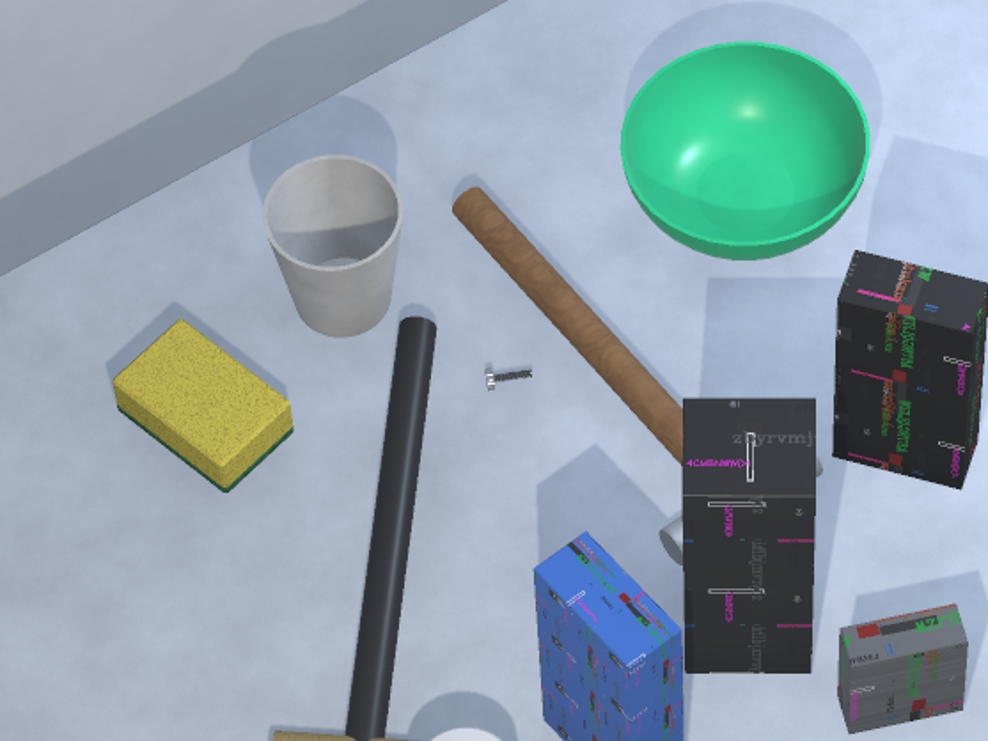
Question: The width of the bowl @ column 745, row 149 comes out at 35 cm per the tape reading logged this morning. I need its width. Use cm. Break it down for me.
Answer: Real size = 35.0 cm (as stated)
No estimate is needed, so the answer is 35.0 cm.
